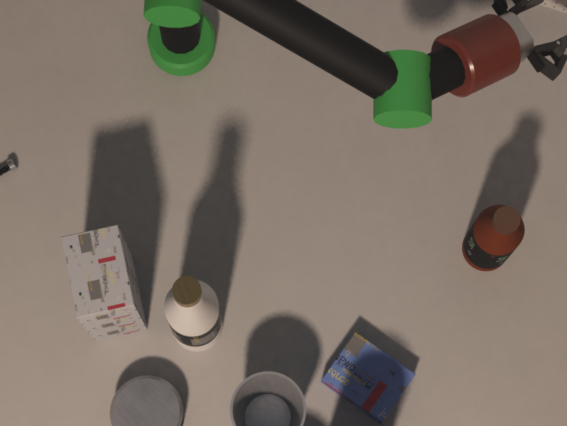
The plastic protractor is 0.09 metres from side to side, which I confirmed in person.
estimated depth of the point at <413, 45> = 1.67 metres.
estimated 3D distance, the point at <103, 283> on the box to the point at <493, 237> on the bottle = 0.44 metres.
